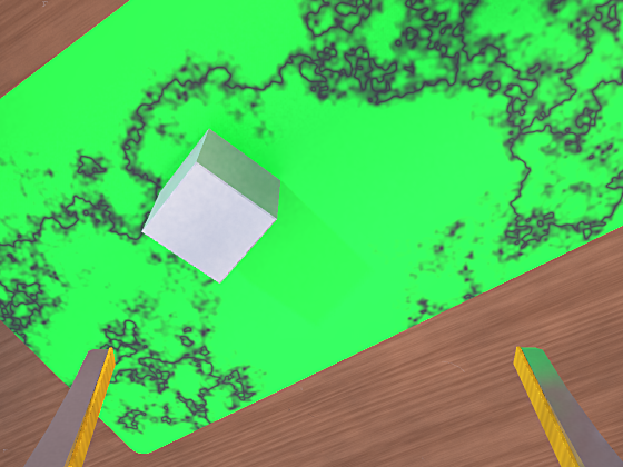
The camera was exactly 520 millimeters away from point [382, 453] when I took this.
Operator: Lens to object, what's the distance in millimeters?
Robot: 520 millimeters
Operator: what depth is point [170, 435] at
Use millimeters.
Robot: 512 millimeters
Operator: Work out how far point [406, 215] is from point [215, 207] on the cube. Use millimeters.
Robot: 128 millimeters
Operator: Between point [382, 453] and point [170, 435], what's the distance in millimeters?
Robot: 164 millimeters
